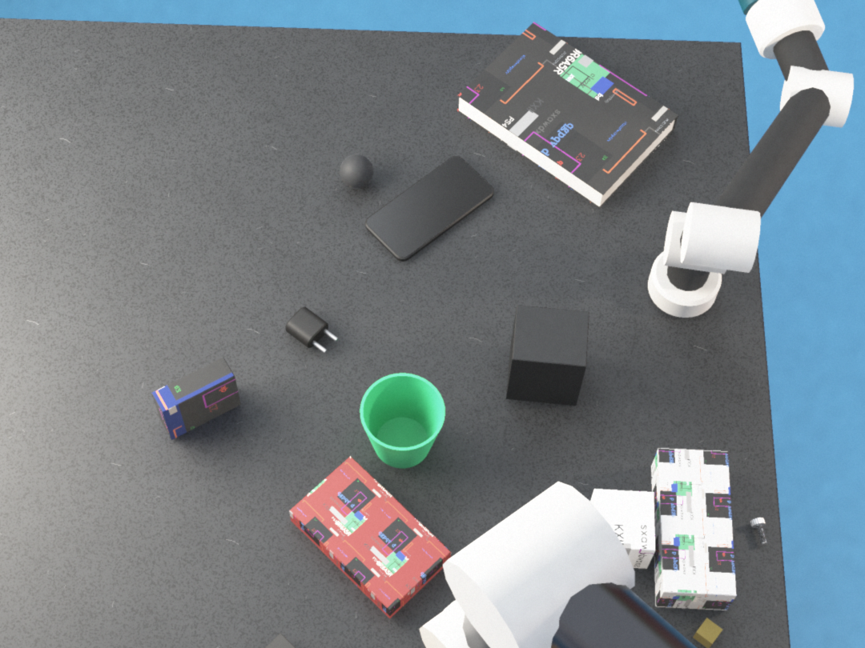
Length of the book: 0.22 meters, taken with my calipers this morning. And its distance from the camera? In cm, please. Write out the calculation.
True size ≈ 22.0 cm (your figure)
Edge pixels: (492, 61), (641, 163)
Apparent size = sqrt((641 - 492)^2 + (163 - 61)^2) = 181 px
Focal length ≈ 1470 px
Depth = focal length * true size / apparent size = 1470 * 22.0 / 181 = 178.7 cm
